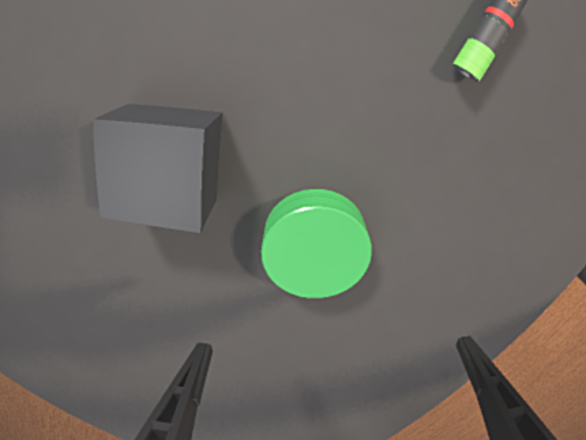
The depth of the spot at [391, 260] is 18.9 centimeters.
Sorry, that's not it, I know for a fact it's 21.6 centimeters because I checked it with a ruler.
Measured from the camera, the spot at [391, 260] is 21.6 centimeters away.
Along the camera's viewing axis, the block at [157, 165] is 14.9 centimeters out.
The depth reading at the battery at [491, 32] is 13.4 centimeters.
